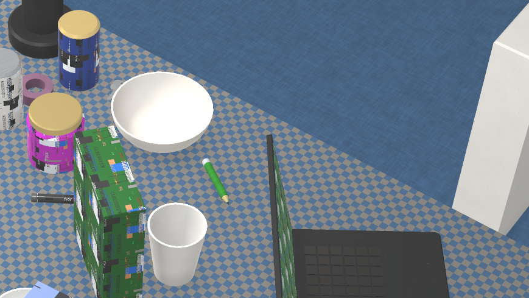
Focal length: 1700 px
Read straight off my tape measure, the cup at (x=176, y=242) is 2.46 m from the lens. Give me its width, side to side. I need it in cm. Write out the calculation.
Distance ≈ 246.0 cm (your figure)
Edge pixels: (150, 244), (202, 244)
Apparent size = 202 − 150 = 52 px
Physical size = distance × apparent size ÷ focal length = 246.0 × 52 ÷ 1700 = 7.5 cm
